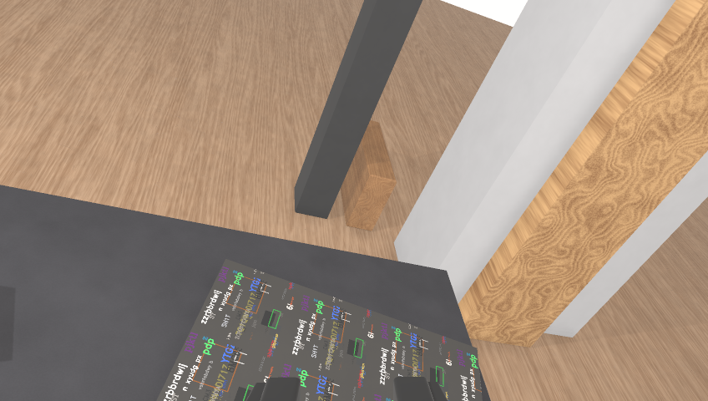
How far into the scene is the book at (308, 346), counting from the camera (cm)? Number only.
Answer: 35.9
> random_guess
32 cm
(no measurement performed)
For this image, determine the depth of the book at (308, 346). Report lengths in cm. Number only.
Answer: 35.9
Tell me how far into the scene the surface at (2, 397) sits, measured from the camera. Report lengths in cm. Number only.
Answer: 27.7
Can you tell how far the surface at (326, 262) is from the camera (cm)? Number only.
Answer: 44.8
